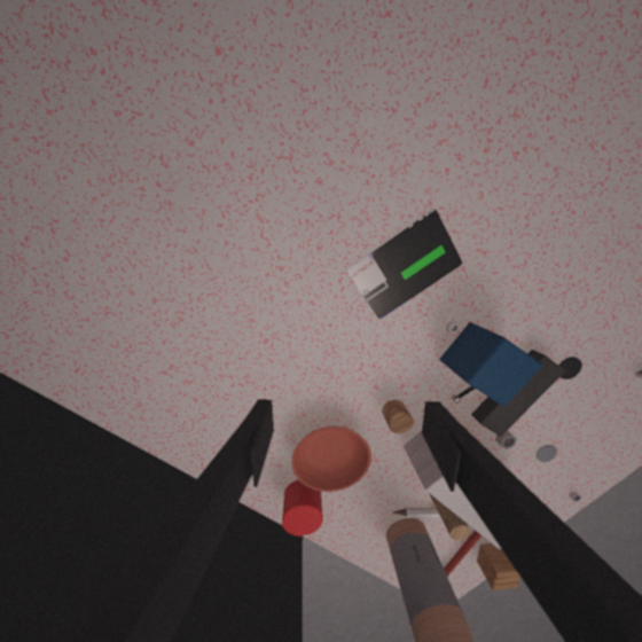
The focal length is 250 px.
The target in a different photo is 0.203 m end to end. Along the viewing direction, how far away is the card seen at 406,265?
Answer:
0.213 m
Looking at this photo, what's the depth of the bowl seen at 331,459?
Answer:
0.262 m
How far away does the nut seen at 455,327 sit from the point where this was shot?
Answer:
0.231 m
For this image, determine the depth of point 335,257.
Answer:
0.209 m
